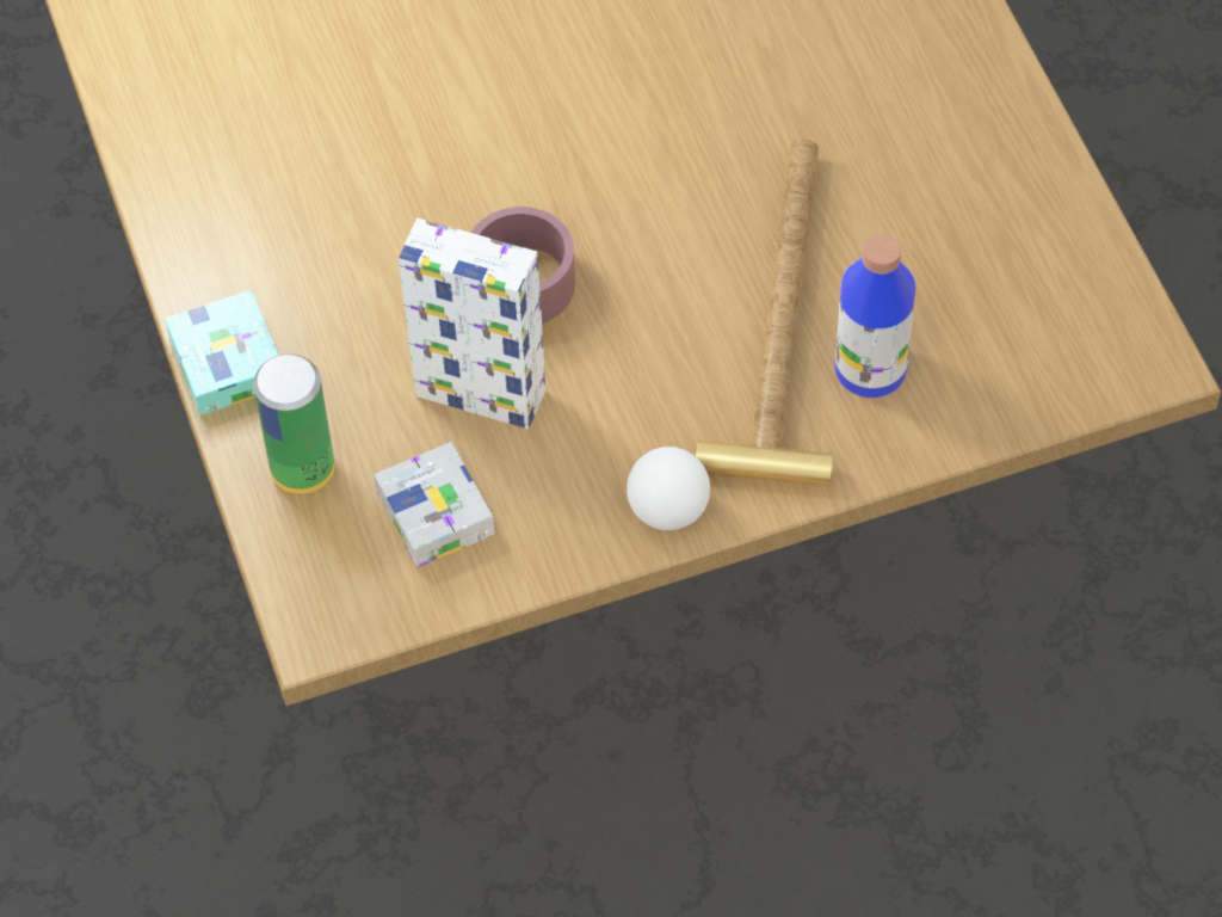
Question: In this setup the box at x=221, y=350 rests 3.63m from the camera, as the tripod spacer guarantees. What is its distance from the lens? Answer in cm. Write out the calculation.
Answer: Distance ≈ 363.0 cm, as given
Answer: 363.0 cm
